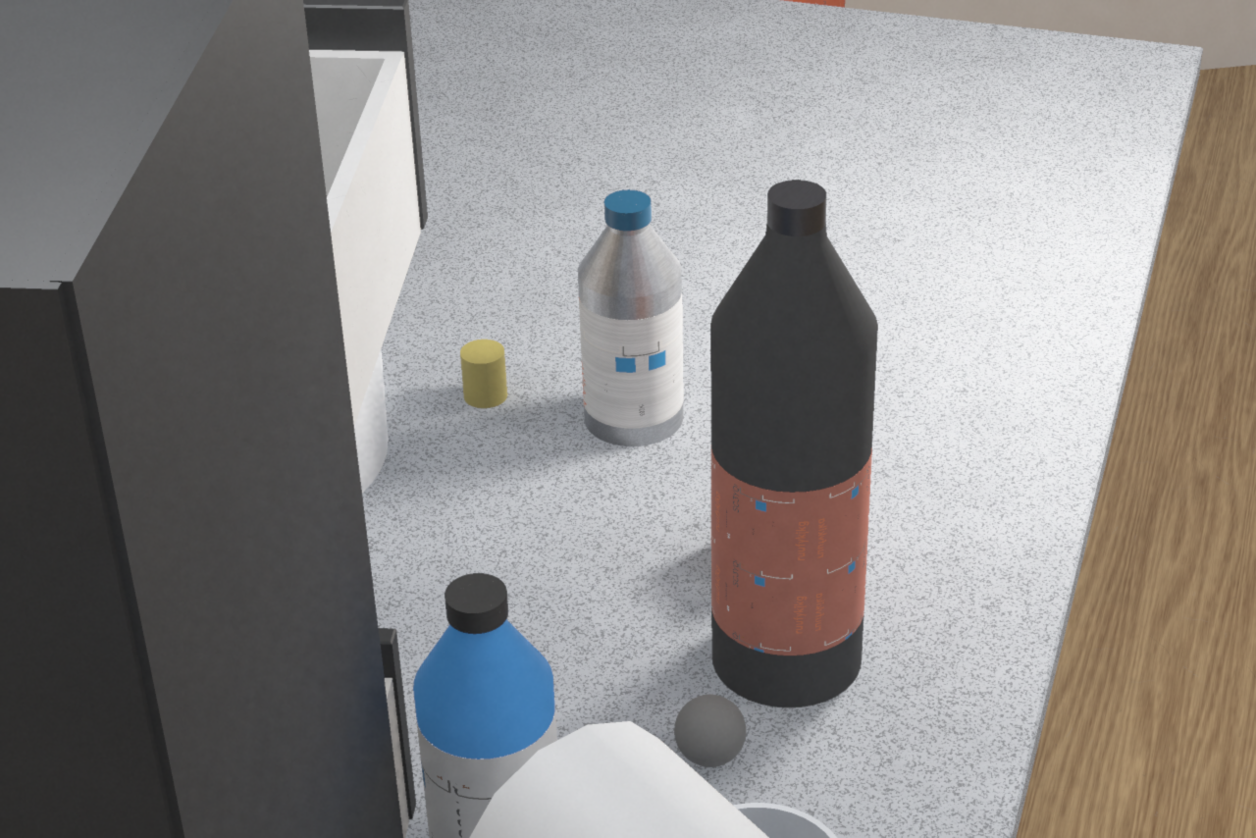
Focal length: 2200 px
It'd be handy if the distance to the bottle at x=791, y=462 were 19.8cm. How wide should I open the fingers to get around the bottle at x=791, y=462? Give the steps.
Distance from the camera ~ 117.6 cm
Edge pixels: (710, 444), (871, 444)
Apparent size = 871 - 710 = 161 px
Actual size = distance from the camera * apparent size / focal length = 117.6 * 161 / 2200 = 8.6 cm
